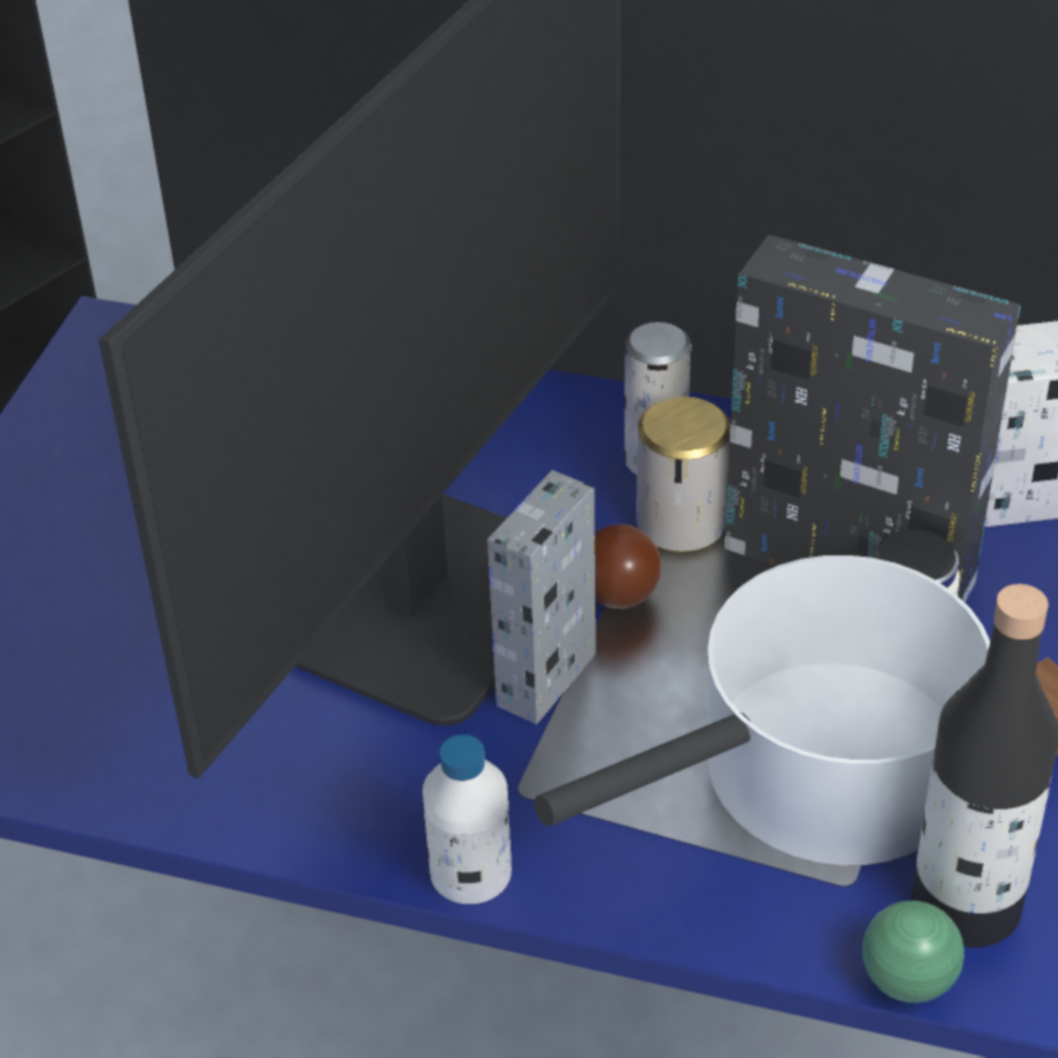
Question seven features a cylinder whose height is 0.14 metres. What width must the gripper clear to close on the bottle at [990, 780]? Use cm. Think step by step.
Depth ≈ 139.3 cm
Endpoints: (934, 753), (1050, 777)
Span in pixels = √((1050 - 934)² + (777 - 753)²) = 118 px
Focal length ≈ 2190 px
Real span = depth · span in pixels / focal length = 139.3 · 118 / 2190 = 7.5 cm
